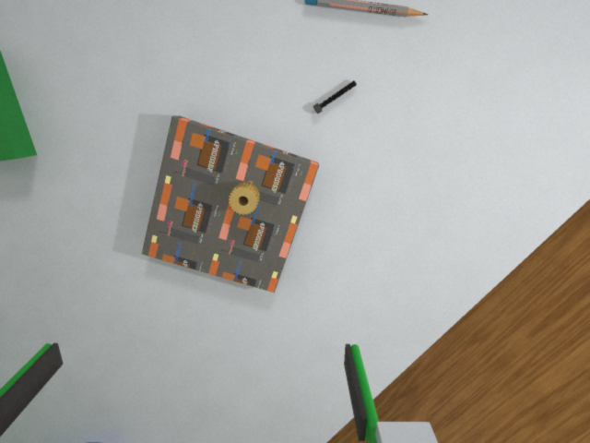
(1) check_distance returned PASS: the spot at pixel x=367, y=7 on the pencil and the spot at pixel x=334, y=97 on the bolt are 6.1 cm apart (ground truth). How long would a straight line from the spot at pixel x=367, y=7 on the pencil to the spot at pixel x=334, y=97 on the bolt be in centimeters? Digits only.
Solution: 6.1
